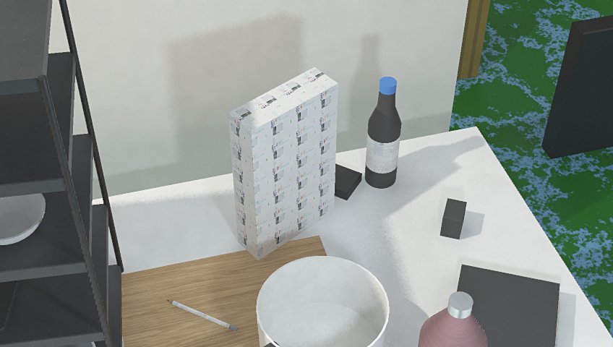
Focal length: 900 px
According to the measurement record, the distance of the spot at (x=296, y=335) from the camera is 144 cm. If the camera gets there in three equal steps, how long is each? 48 cm.
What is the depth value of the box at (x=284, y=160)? 145 cm.
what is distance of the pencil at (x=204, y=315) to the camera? 147 cm.
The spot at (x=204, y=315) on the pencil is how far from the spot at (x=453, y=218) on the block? 46 cm.
